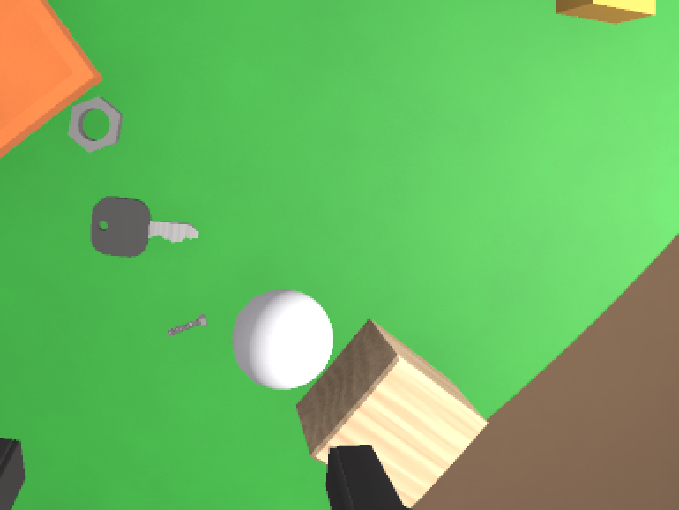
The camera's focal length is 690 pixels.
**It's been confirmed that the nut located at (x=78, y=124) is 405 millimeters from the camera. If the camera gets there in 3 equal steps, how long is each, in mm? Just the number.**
135

